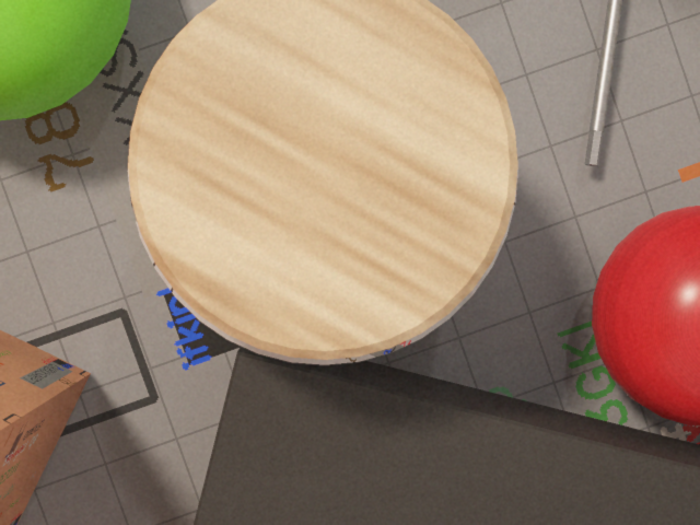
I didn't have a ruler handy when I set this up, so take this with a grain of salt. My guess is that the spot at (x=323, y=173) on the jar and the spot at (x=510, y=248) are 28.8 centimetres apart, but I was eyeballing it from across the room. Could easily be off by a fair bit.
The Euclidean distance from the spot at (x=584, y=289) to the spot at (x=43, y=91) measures 16.4 centimetres.
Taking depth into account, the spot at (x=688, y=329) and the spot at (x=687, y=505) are 4.5 centimetres apart.
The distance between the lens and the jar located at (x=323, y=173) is 20.9 centimetres.
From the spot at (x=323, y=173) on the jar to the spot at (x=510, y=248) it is 11.9 centimetres.
